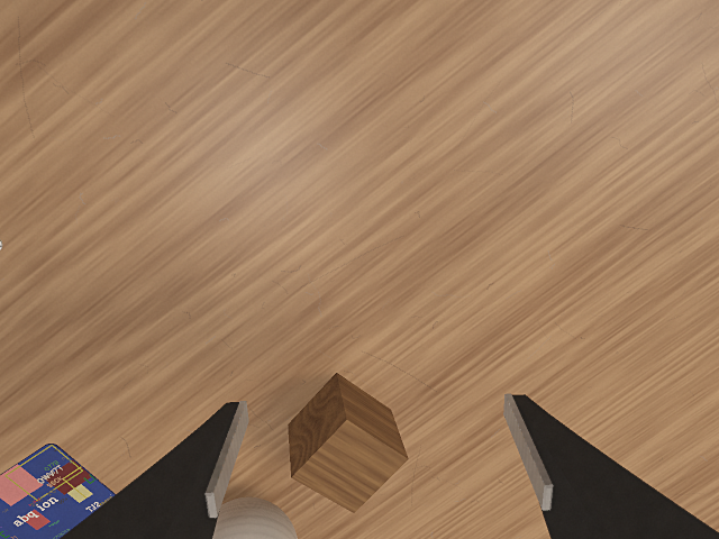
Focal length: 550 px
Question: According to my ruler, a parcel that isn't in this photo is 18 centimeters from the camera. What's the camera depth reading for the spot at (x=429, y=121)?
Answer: Roughly 18.7 centimeters.

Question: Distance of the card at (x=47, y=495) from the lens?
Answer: About 21.7 centimeters from the camera.

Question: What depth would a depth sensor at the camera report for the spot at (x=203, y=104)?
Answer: Depth: 17.4 centimeters.

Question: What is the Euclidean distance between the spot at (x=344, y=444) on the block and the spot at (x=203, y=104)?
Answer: roughly 12.4 centimeters

